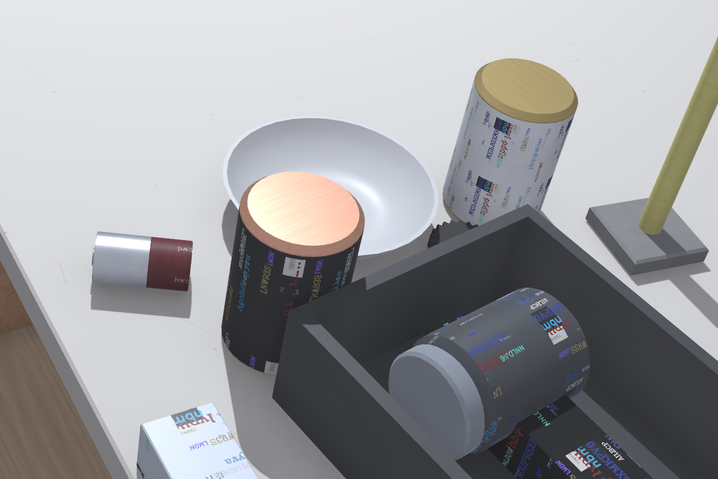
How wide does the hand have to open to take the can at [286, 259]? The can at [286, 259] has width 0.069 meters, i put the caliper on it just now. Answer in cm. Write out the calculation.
Real span ≈ 6.9 cm (given)
There's nothing to calculate: the width is 6.9 cm.
